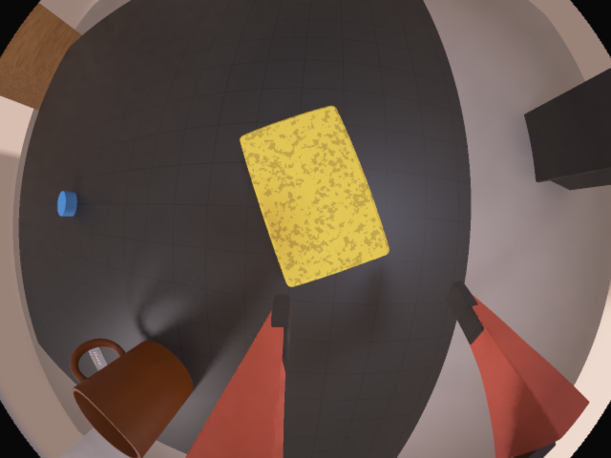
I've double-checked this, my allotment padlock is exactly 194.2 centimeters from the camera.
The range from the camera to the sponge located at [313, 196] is 12.9 centimeters.
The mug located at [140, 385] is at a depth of 11.3 centimeters.
